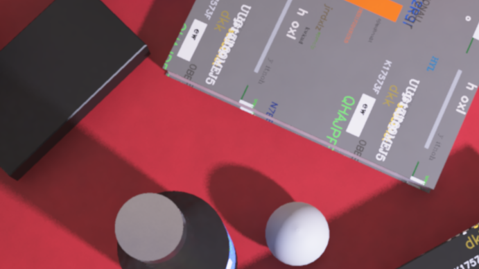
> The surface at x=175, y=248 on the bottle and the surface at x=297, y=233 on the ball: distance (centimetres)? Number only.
19.7
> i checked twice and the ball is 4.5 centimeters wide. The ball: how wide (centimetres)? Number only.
4.5
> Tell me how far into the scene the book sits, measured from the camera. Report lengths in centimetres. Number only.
68.4
